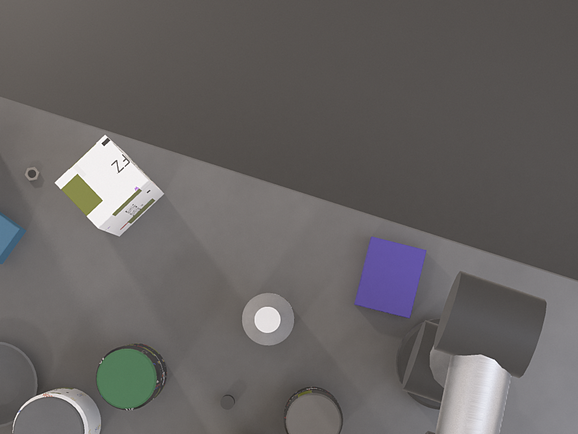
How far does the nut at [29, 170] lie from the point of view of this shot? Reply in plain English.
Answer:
Its depth is about 1.95 m.
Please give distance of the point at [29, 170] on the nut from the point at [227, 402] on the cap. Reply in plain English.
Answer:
Around 0.39 m, point to point.
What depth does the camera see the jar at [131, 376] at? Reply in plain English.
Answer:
Its depth is about 1.81 m.
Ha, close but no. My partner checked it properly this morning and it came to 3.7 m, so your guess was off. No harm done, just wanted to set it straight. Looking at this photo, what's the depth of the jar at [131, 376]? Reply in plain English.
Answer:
3.7 m.
